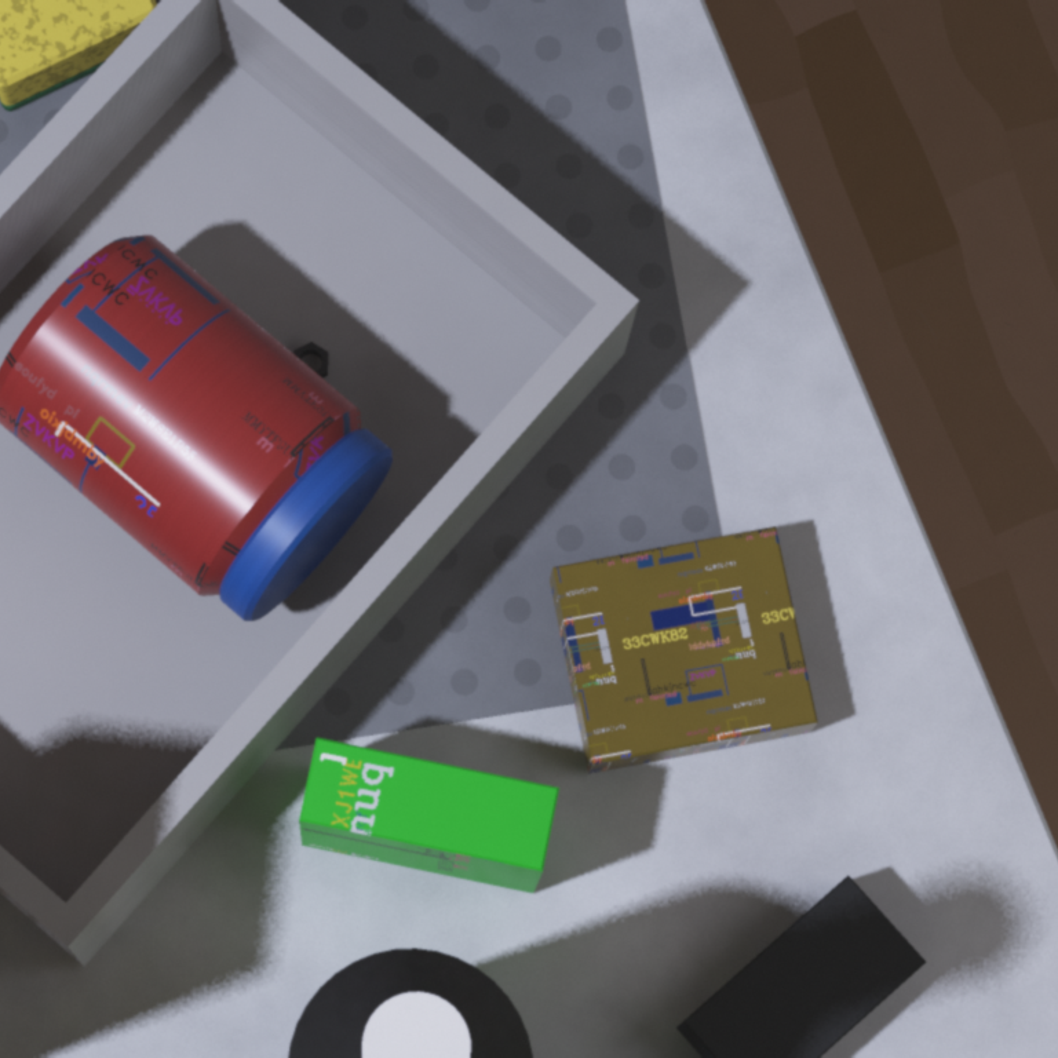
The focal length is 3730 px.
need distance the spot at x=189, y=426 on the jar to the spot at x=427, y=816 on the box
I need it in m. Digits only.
0.16

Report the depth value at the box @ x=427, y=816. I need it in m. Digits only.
1.28

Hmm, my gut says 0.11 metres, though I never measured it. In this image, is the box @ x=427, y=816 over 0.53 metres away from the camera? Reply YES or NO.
YES

